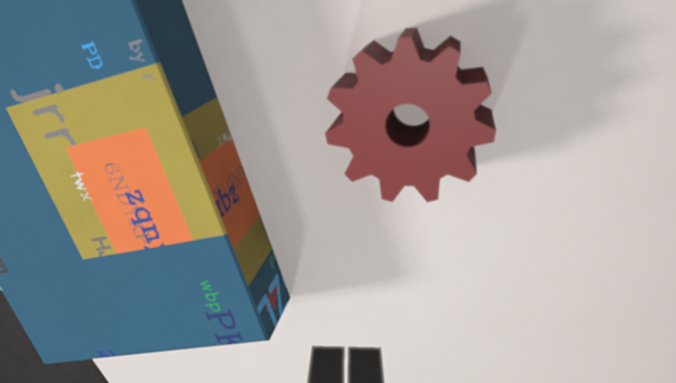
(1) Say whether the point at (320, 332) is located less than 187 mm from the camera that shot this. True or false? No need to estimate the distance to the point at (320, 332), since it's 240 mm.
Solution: False
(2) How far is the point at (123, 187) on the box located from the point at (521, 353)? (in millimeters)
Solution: Roughly 173 mm
